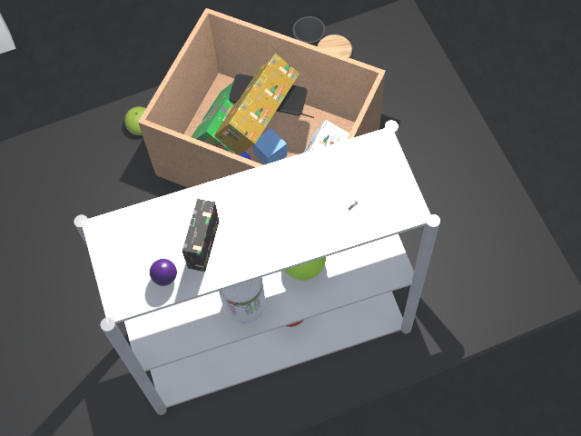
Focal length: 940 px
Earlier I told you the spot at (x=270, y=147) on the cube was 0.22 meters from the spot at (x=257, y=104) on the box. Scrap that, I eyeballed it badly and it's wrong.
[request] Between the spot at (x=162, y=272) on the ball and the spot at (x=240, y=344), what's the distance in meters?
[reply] 0.54 meters.
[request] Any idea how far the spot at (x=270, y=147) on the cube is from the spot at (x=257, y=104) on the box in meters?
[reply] 0.16 meters.
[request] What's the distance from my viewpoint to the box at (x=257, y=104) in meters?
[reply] 1.85 meters.
